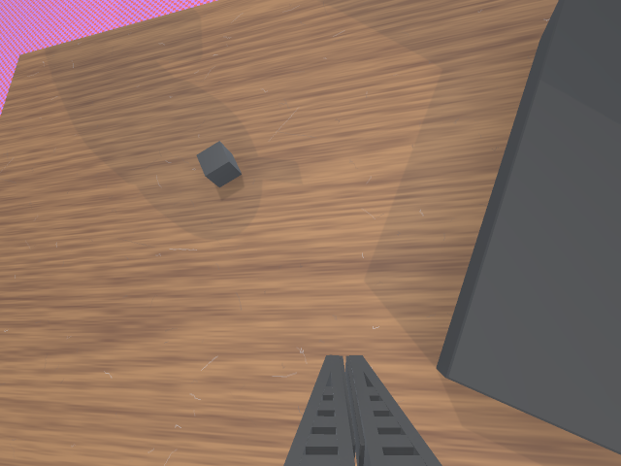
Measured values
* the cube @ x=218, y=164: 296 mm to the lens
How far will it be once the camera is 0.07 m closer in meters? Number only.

0.226

